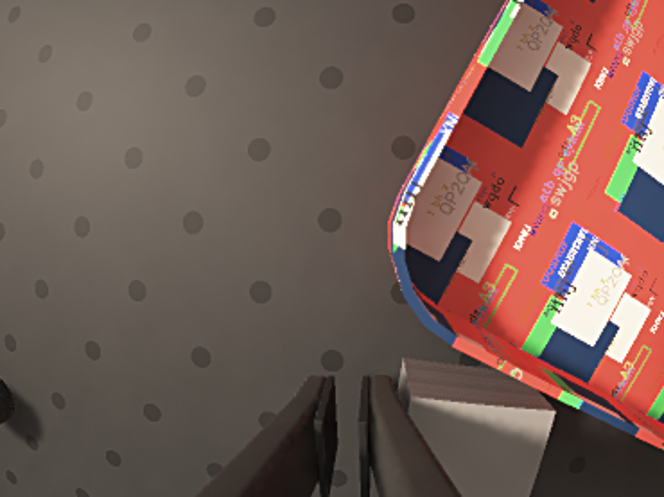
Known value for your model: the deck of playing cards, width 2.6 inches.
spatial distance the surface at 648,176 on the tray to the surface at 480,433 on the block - 4 inches
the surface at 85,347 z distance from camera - 7 inches
